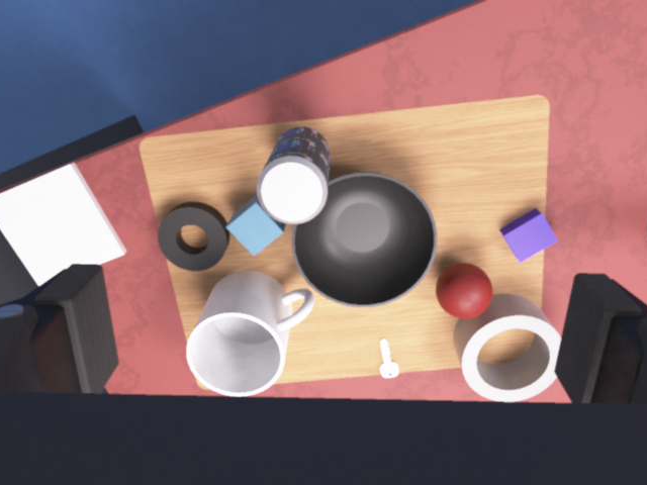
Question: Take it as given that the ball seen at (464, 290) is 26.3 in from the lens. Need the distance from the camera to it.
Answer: 26.3 in

